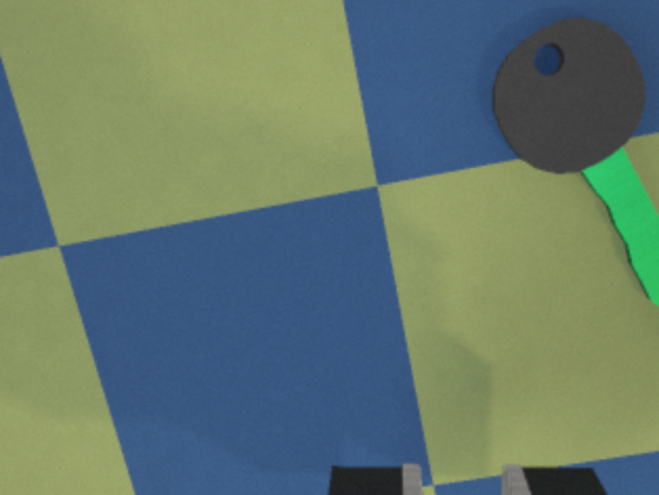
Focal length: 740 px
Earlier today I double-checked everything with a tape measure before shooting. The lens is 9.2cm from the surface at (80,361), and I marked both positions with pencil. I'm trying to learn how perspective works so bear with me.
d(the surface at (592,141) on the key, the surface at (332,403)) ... 4.3cm
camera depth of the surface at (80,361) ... 9.2cm
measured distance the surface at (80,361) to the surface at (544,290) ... 5.7cm
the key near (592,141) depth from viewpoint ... 7.9cm
